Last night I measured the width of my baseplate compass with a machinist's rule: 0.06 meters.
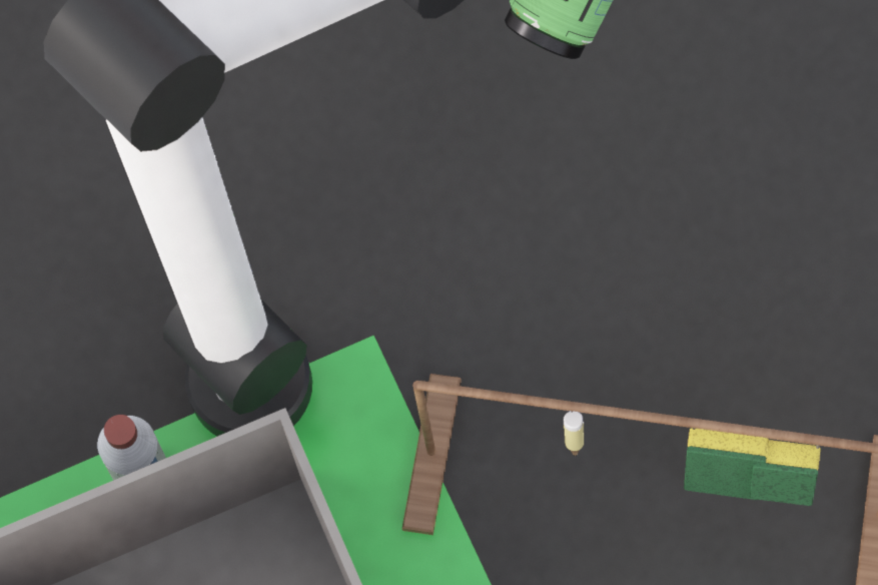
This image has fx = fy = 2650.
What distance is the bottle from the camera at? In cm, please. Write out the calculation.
Real size: about 5.4 cm
Edges: (100, 454), (153, 431)
Size in the image = sqrt((153 - 100)^2 + (454 - 431)^2) = 58 px
Depth = focal length * real size / size in the image = 2650 * 5.4 / 58 = 246.7 cm
